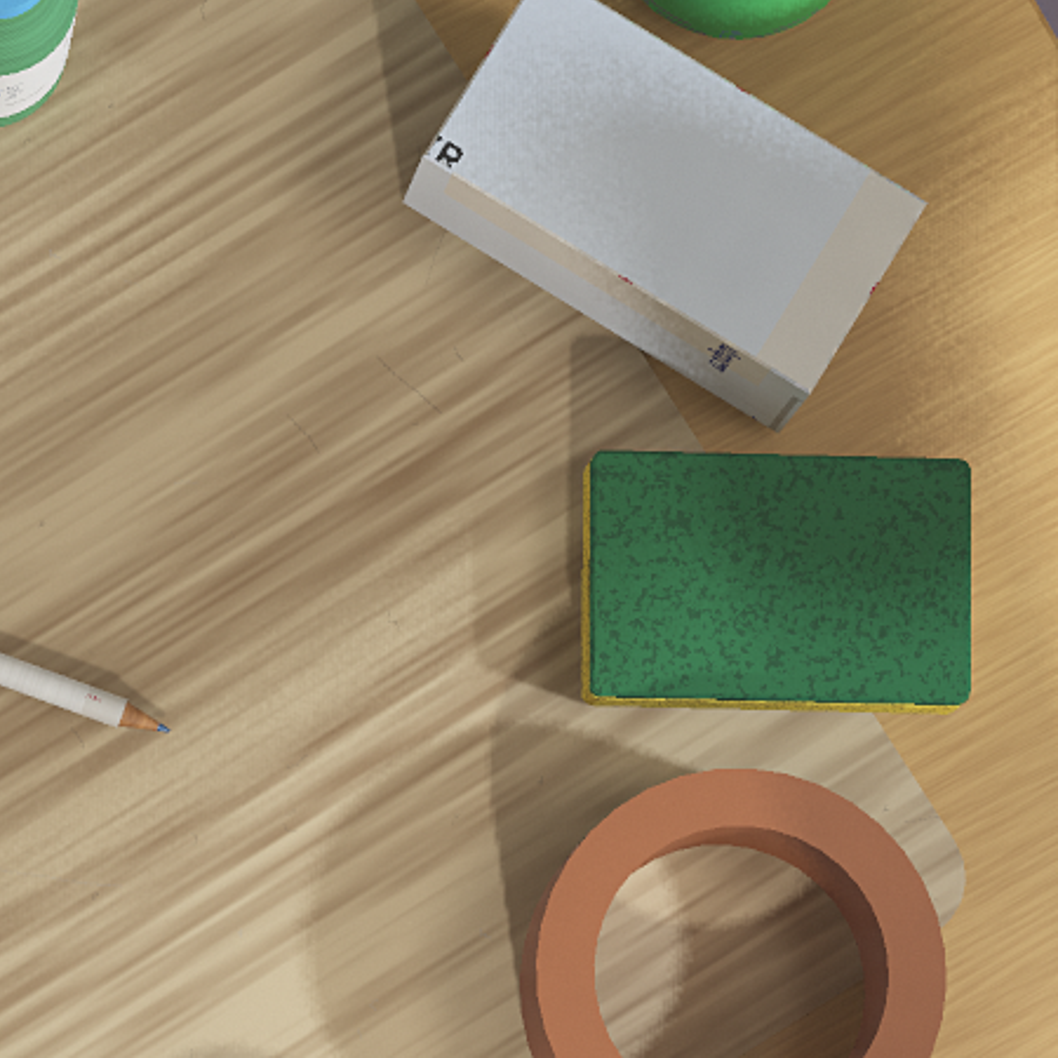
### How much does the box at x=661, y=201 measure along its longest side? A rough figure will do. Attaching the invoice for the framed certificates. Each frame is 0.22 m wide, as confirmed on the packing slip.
0.1 m.

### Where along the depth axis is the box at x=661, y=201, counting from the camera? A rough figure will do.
2.3 m.

